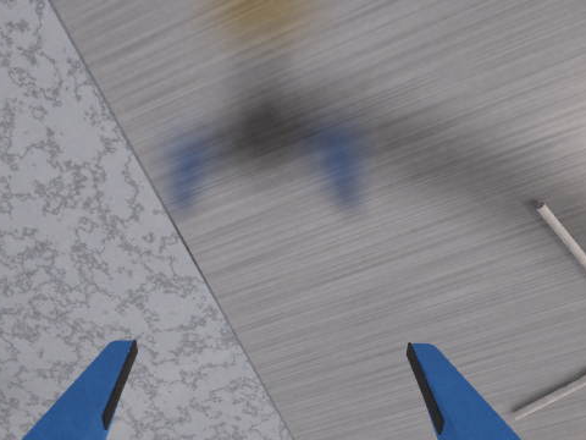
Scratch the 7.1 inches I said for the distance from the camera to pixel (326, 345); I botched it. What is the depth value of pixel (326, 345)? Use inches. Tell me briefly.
It's 7.6 inches away.
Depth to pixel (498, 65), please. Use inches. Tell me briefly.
Estimated at 5.7 inches.
